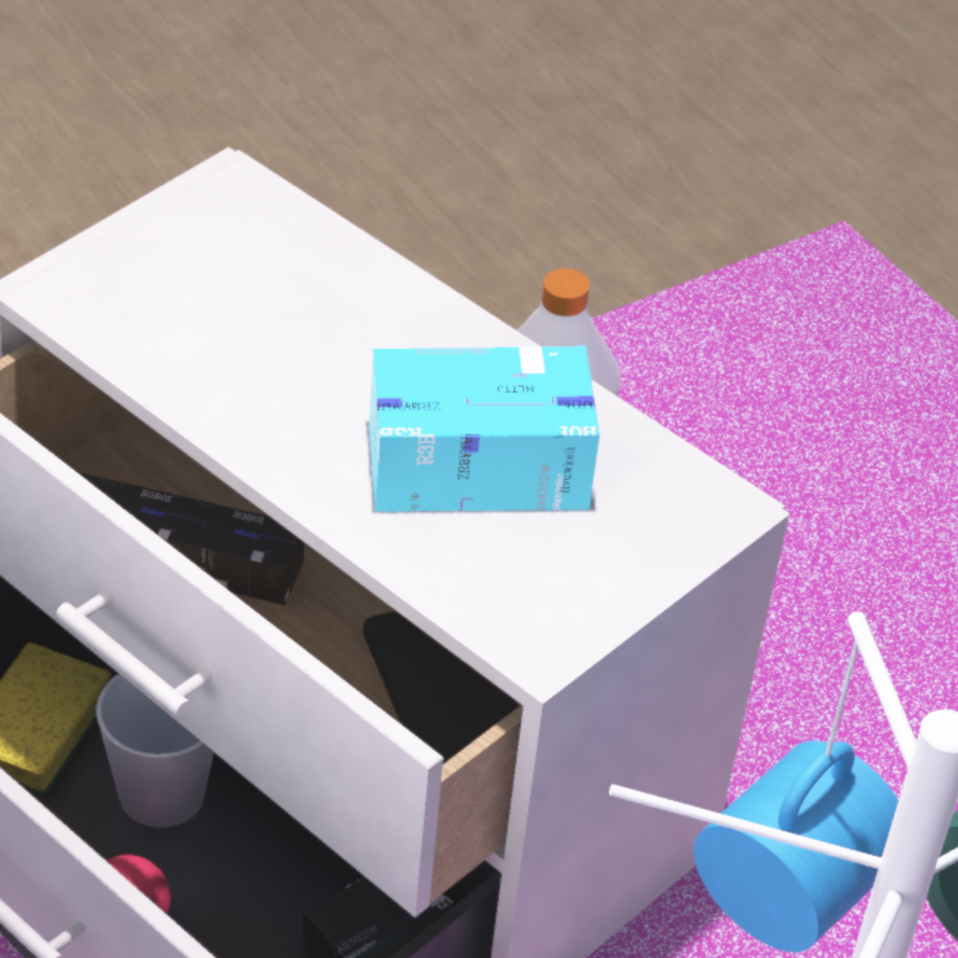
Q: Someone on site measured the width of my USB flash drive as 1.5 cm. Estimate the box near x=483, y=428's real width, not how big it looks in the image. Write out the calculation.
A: Depth ≈ 153.9 cm
Edges: (369, 428), (598, 428)
Size in the image = 598 − 369 = 229 px
Focal length ≈ 2650 px
True size = depth × size in the image ÷ focal length = 153.9 × 229 ÷ 2650 = 13.3 cm
